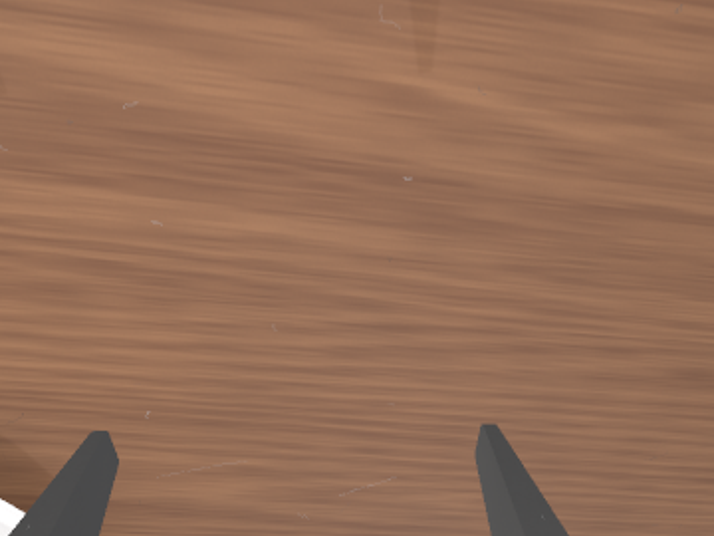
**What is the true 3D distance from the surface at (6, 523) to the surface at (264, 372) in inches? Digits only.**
4.9

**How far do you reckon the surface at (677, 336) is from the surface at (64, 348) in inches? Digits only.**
7.9

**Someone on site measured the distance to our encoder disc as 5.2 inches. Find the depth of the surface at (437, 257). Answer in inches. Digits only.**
6.3

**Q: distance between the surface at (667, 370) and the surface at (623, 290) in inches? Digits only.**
1.8

